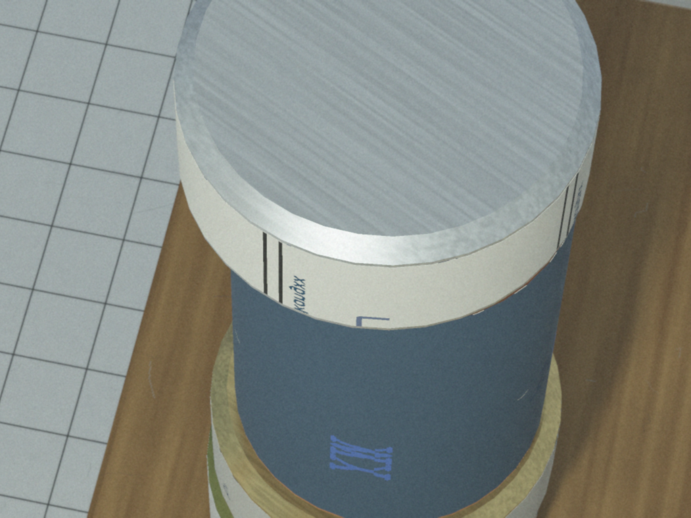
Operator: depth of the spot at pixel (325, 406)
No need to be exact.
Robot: 64 cm
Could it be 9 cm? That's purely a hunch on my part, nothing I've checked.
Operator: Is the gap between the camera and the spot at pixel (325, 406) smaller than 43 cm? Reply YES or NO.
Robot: NO
